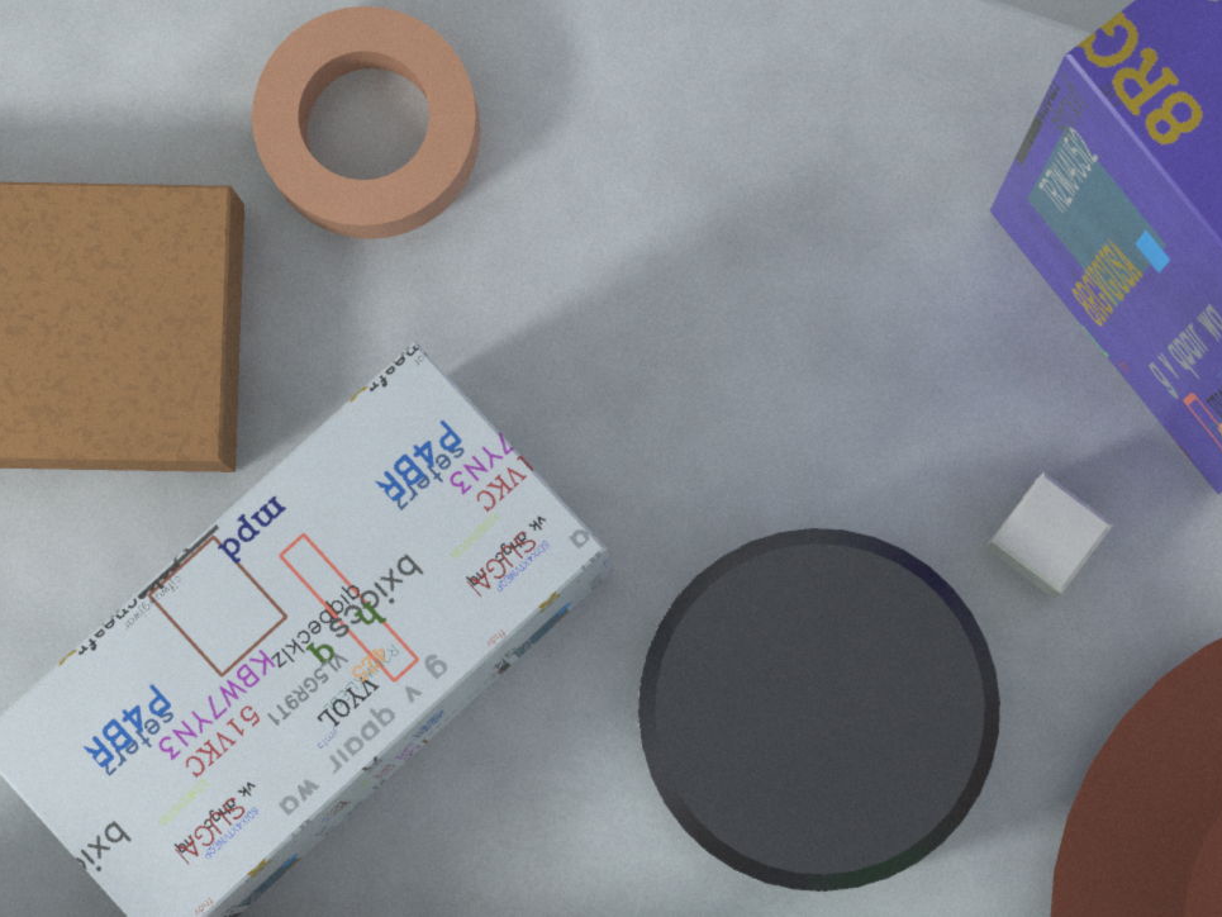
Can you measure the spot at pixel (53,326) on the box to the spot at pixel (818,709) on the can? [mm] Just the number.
204
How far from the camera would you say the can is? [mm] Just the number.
777
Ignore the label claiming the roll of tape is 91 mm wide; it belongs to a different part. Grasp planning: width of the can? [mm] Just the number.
84
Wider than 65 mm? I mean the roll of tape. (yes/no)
no
